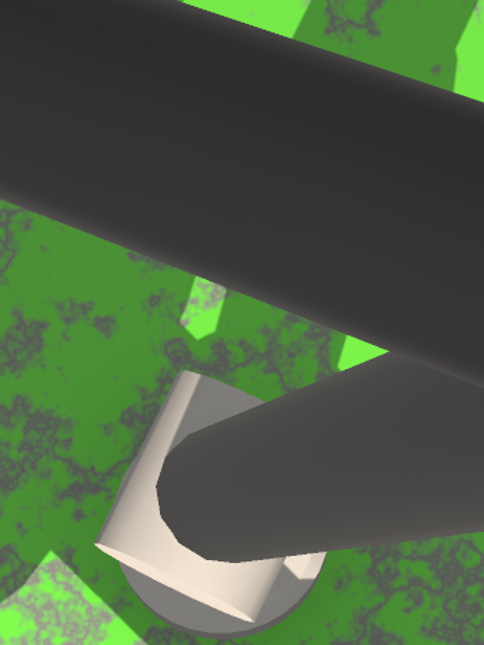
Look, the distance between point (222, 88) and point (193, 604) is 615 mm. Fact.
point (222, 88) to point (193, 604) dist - 615 mm.
